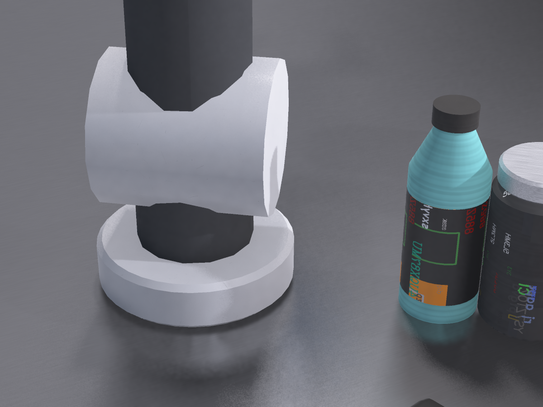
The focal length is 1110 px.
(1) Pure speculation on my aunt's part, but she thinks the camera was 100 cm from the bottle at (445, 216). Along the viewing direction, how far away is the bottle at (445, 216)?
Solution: 71 cm
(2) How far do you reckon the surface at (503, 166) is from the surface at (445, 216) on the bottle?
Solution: 5 cm
